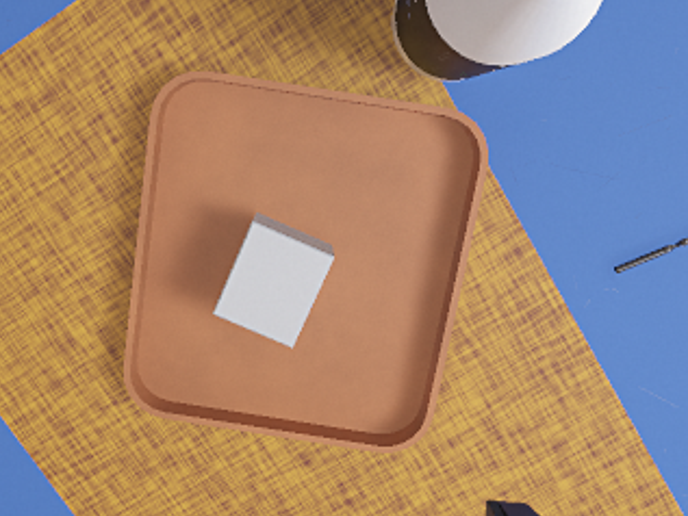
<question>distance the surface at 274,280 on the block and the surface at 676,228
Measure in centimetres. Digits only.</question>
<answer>22</answer>
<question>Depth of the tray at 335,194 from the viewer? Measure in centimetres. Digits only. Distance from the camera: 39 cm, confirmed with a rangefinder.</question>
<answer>39</answer>
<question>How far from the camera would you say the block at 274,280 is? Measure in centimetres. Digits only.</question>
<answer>35.8</answer>
